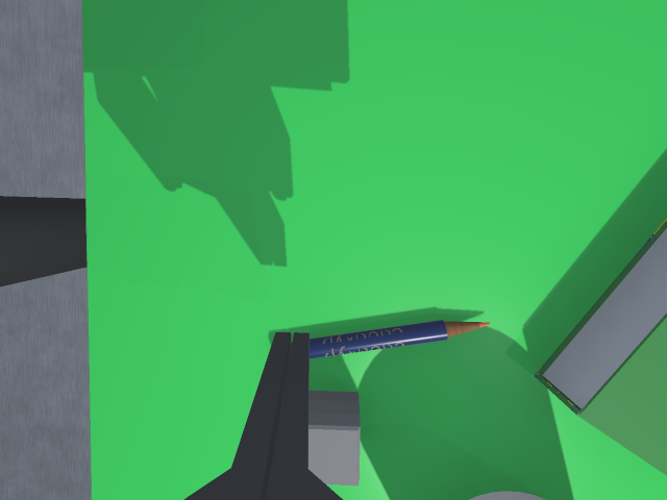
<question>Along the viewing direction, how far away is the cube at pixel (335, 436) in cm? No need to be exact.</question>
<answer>12 centimeters.</answer>
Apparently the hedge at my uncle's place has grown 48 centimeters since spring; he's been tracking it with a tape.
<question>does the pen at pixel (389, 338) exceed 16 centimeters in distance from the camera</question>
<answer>No.</answer>
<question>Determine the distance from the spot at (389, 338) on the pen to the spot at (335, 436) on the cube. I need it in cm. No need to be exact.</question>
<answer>4 centimeters.</answer>
